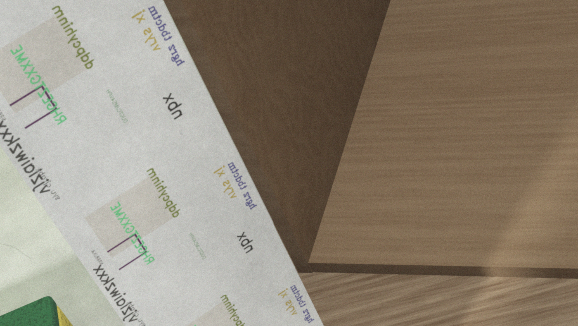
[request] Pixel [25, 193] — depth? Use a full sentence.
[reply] The distance between the lens and pixel [25, 193] is 61.4 cm.
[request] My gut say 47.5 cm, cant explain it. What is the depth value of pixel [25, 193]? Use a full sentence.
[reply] Along the camera's viewing axis, pixel [25, 193] is 61.4 cm out.
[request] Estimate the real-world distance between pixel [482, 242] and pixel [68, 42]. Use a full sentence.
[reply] A string stretched from pixel [482, 242] to pixel [68, 42] would measure 25.1 cm.
